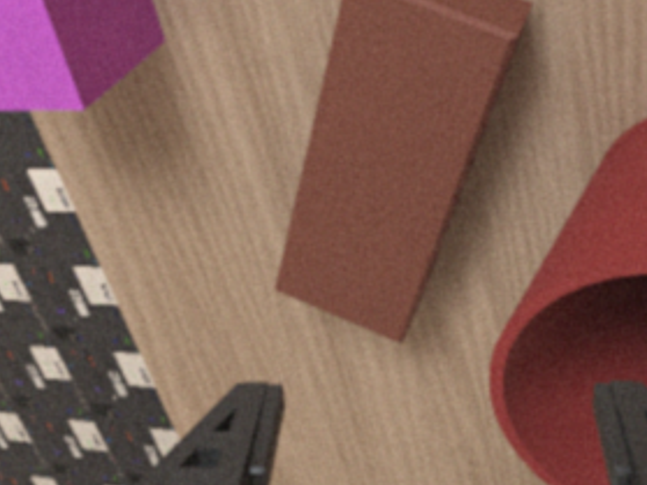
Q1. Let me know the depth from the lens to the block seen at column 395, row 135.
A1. 23.7 cm

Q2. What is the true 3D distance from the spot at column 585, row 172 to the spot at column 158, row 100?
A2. 13 cm

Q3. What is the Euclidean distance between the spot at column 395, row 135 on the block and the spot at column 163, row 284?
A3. 13.2 cm

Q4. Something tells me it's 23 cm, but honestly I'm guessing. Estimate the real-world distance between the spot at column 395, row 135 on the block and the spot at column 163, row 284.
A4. 13.2 cm

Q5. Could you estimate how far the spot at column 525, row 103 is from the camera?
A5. 24.1 cm

